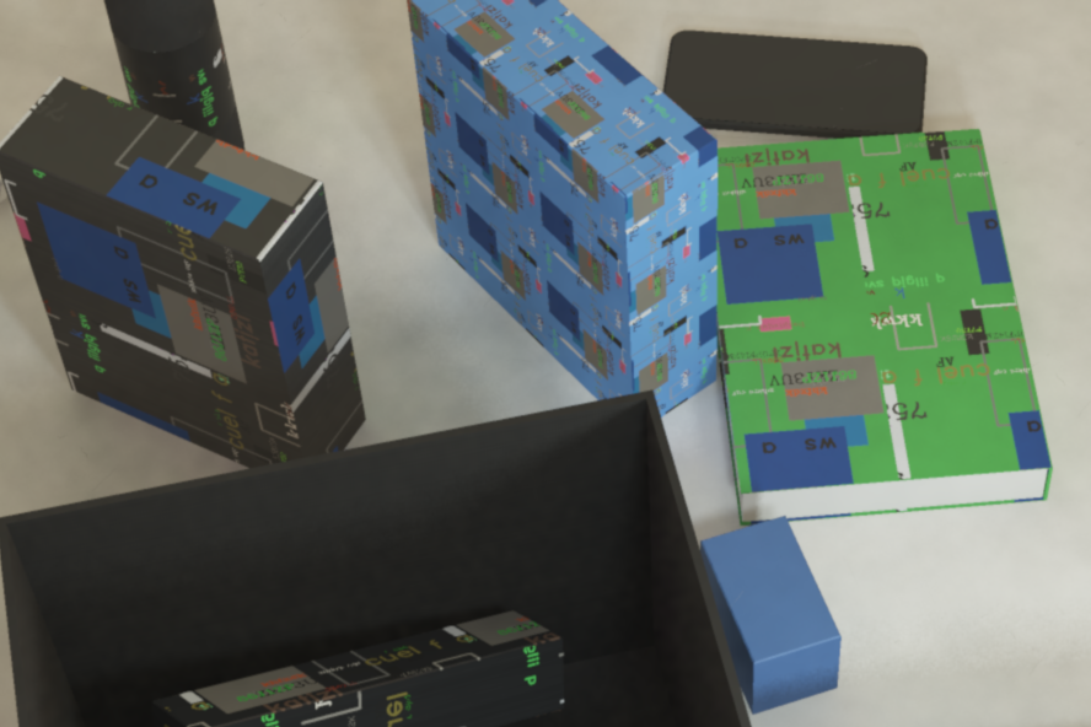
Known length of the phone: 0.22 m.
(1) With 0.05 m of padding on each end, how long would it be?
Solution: 0.32 m
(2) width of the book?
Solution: 0.24 m
